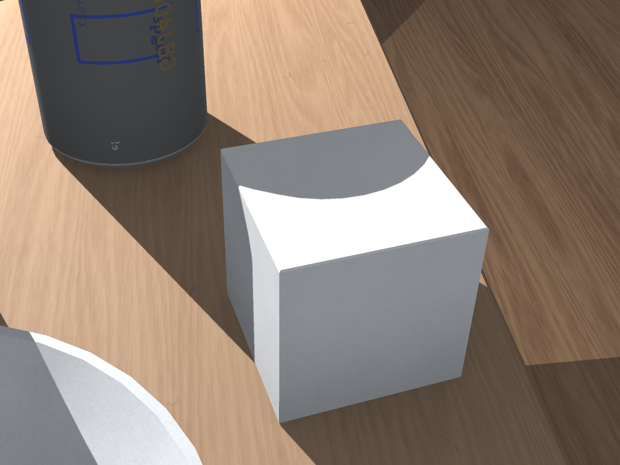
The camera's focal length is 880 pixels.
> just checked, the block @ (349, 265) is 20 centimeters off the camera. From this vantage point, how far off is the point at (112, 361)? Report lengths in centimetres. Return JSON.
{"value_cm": 24}
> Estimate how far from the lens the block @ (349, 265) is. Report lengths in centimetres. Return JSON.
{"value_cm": 20}
